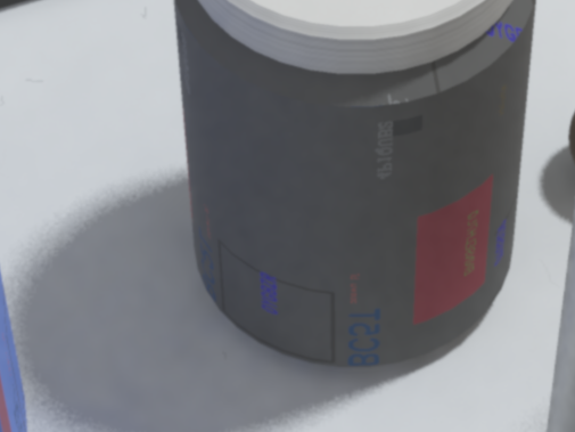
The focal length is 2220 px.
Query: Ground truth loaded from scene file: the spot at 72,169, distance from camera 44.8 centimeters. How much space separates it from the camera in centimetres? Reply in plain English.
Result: The spot at 72,169 has a depth from the camera of 44.8 cm.
